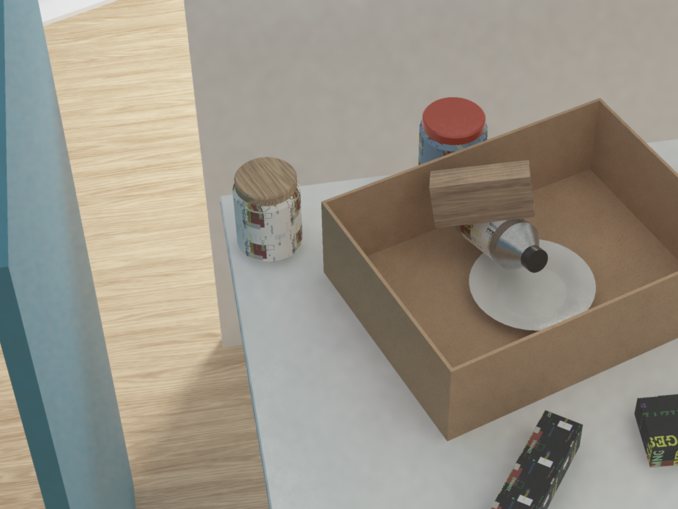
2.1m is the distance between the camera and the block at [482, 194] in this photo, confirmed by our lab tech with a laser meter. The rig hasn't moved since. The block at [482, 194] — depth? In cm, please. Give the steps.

Distance from the camera = 210.0 cm (your figure)
Answer: 210.0 cm
